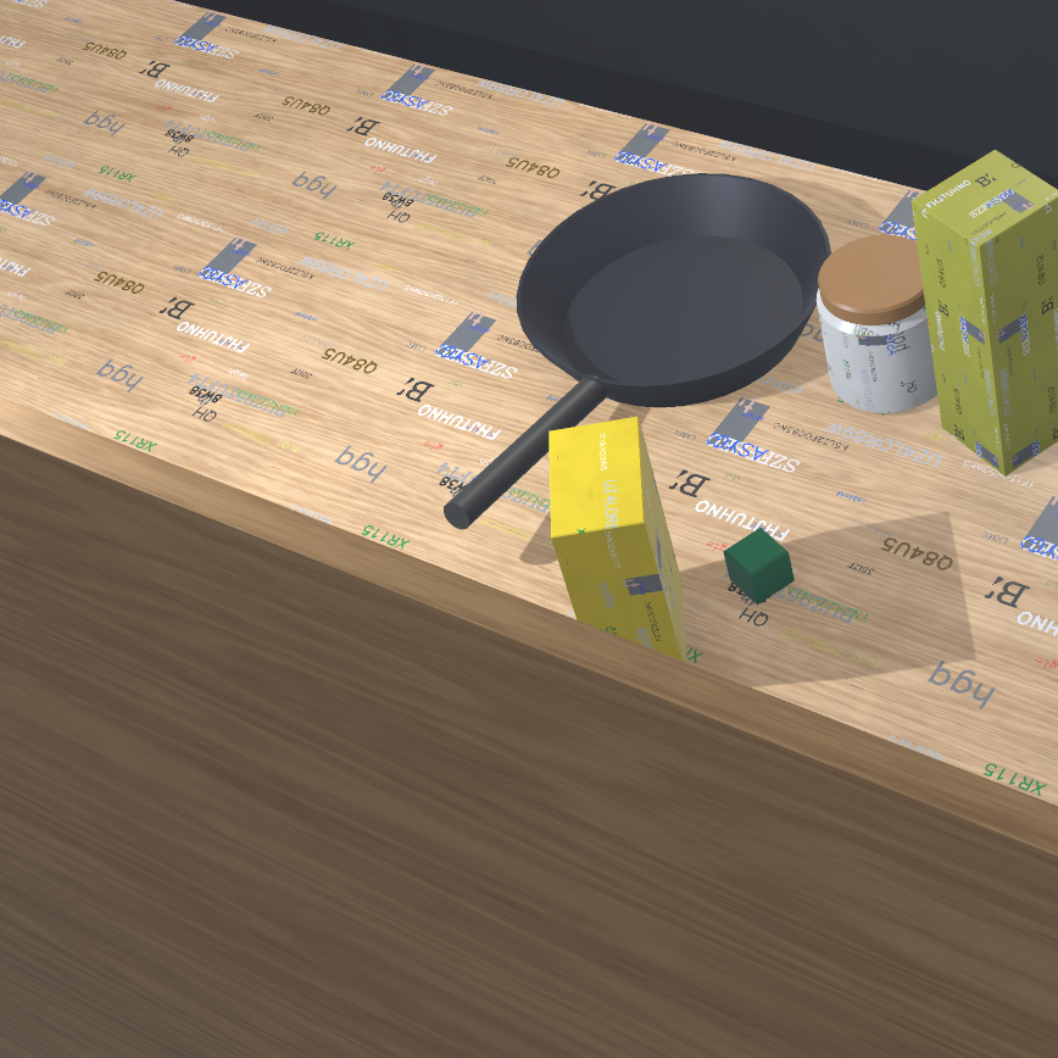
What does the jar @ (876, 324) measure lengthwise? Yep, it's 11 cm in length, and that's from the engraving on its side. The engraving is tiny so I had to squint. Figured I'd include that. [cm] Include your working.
Actual span ~ 11.0 cm (your figure)
Answer: 11.0 cm
